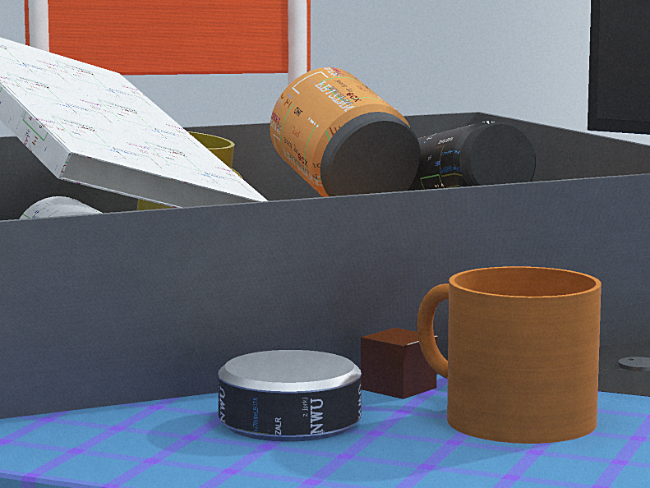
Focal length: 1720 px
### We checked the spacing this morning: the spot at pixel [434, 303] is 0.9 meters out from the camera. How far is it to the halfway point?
0.45 meters

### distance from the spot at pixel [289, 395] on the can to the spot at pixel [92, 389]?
about 0.12 meters

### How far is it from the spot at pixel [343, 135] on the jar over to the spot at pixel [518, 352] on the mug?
about 0.31 meters

